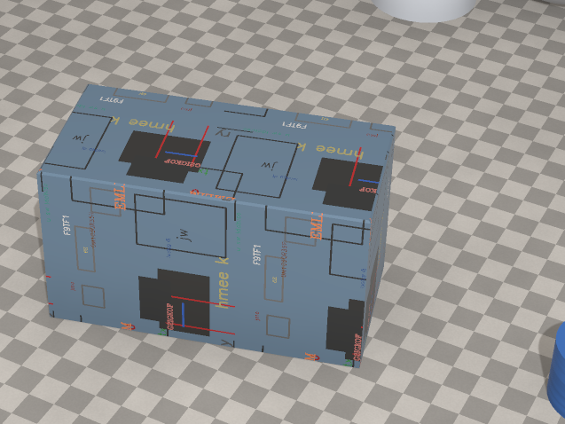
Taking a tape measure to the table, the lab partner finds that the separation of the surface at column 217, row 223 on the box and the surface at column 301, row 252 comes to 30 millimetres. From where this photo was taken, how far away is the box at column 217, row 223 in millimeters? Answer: 509 millimetres
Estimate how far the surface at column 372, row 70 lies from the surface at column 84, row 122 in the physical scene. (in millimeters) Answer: 195 millimetres
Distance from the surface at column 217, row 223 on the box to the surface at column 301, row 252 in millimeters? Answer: 30 millimetres
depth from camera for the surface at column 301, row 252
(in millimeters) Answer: 510 millimetres
